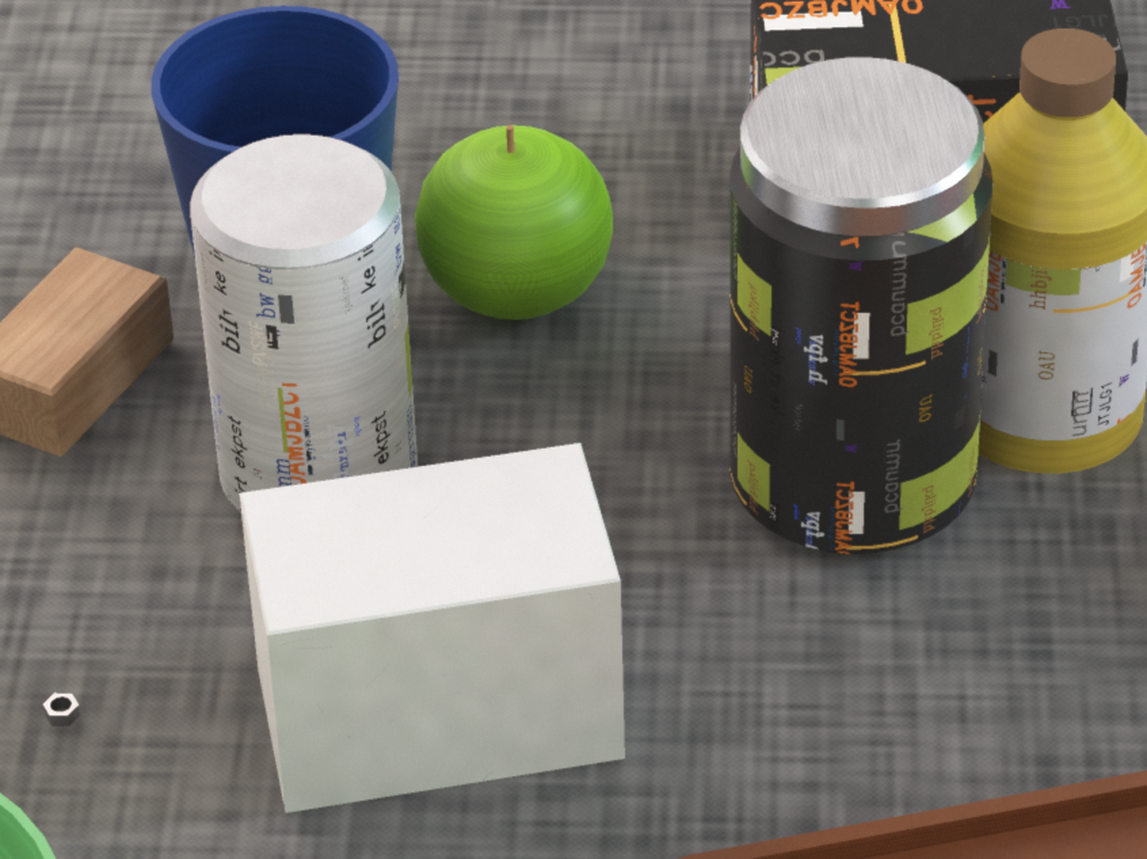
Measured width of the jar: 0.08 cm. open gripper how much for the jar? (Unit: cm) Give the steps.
0.08 cm can't be right, so I'll go by the picture.
Distance from the camera ≈ 129.9 cm
Opposite edges: (730, 305), (986, 305)
Size in pixels = 986 − 730 = 256 px
Focal length ≈ 4110 px
Real size = distance from the camera × size in pixels / focal length = 129.9 × 256 / 4110 = 8.1 cm
